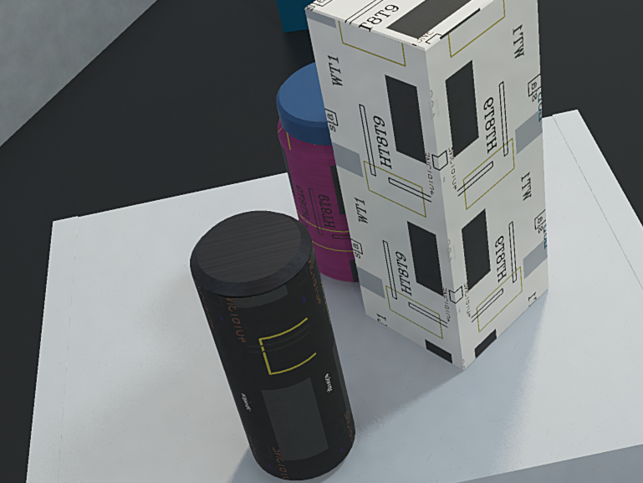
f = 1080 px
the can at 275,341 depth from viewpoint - 45.6 centimetres.
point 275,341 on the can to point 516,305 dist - 16.9 centimetres.
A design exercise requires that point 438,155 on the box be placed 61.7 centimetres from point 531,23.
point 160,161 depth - 321.2 centimetres.
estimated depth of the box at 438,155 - 46.6 centimetres.
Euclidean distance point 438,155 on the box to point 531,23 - 7.4 centimetres.
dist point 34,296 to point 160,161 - 60.1 centimetres.
